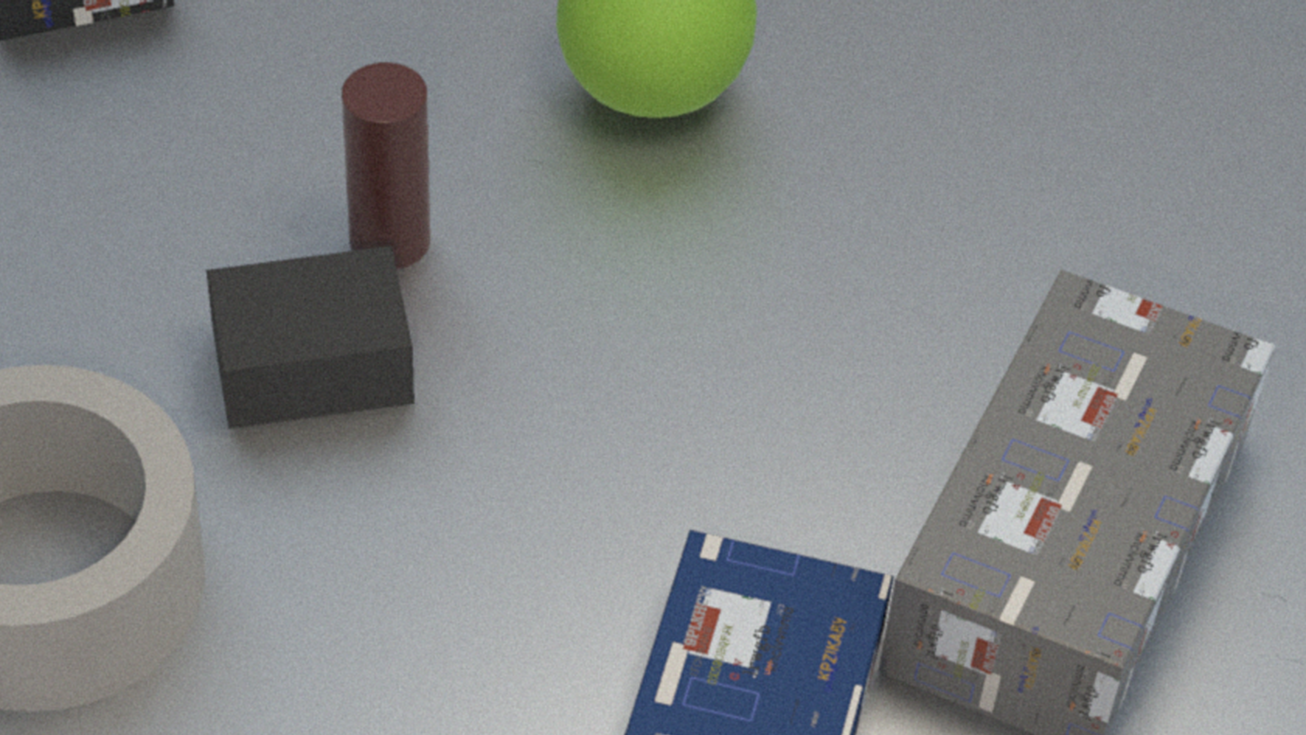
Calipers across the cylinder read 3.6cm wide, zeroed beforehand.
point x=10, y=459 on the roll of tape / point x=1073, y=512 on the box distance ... 44.1cm.
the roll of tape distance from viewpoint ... 126.7cm.
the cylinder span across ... 3.6cm.
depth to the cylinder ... 130.5cm.
